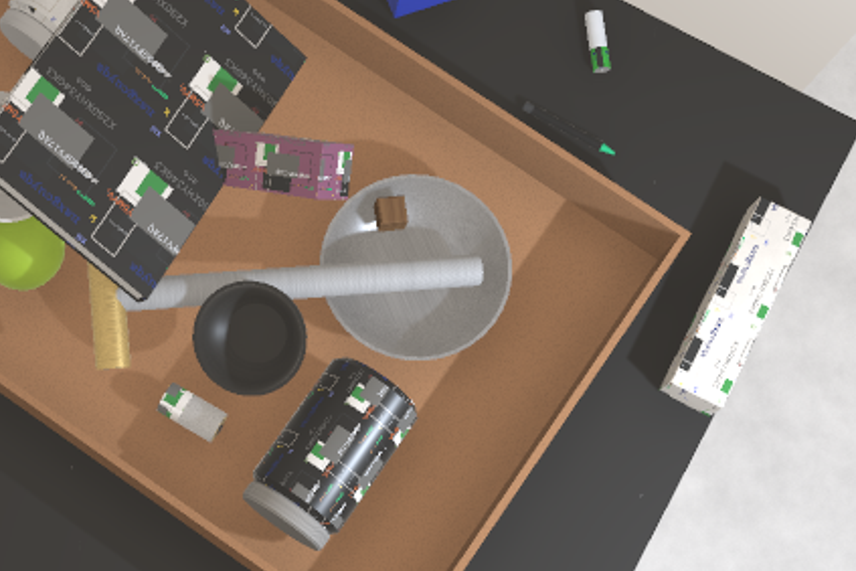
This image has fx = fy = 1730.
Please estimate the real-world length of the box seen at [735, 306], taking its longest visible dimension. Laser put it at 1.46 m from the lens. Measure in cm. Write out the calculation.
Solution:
Depth ≈ 146.0 cm, as given
Edge pixels: (688, 403), (783, 208)
Span in pixels = √((783 − 688)² + (403 − 208)²) = 217 px
Real span = depth × span in pixels ÷ focal length = 146.0 × 217 ÷ 1730 = 18.3 cm
